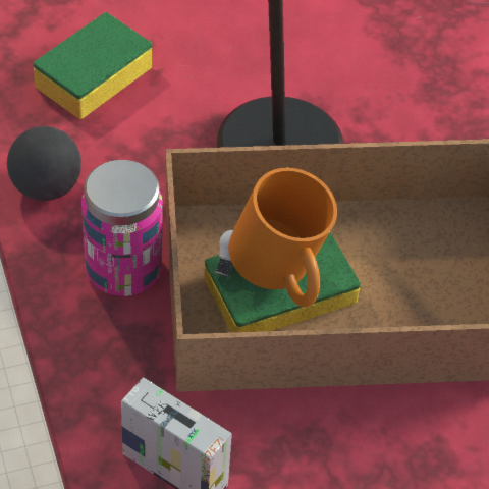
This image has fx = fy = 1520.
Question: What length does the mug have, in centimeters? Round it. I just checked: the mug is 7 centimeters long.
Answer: The span of the mug along its longest direction is 7 centimeters.

